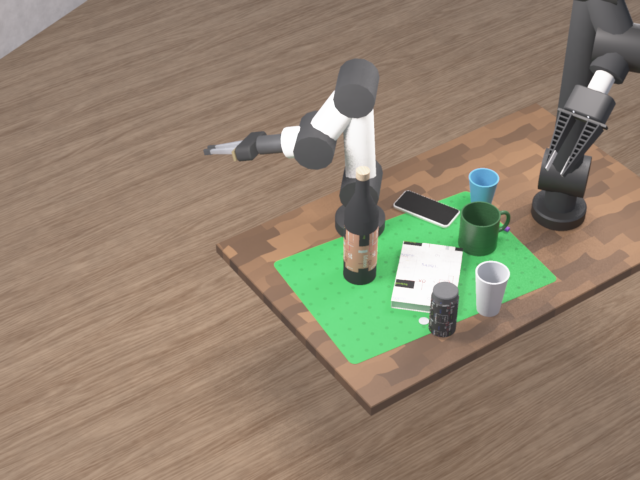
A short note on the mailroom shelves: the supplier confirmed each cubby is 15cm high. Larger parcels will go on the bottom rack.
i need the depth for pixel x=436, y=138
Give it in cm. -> 445cm
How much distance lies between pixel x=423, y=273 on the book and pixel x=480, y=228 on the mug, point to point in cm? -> 17cm
